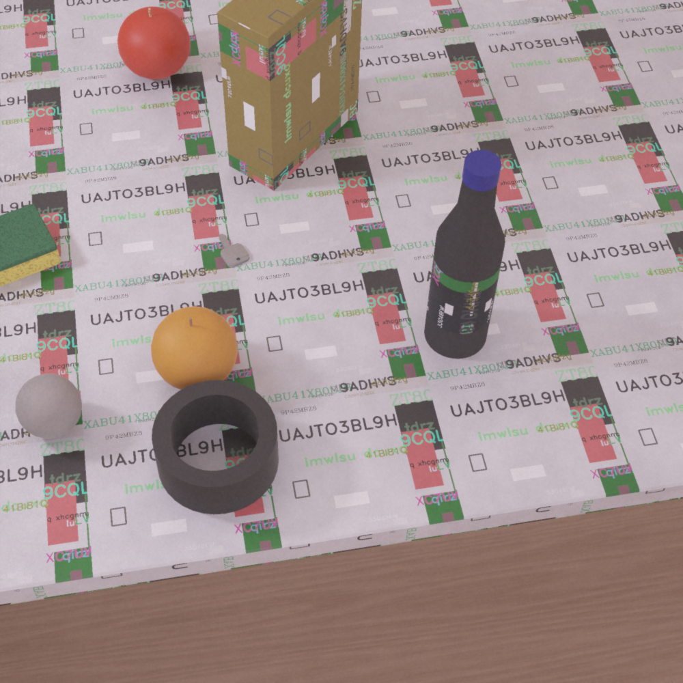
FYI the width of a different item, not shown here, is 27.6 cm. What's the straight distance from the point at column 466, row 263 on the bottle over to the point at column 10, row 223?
46.6 cm
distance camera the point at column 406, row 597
191.3 cm
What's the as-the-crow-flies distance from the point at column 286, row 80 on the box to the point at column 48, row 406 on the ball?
38.7 cm
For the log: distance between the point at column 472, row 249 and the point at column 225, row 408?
25.9 cm
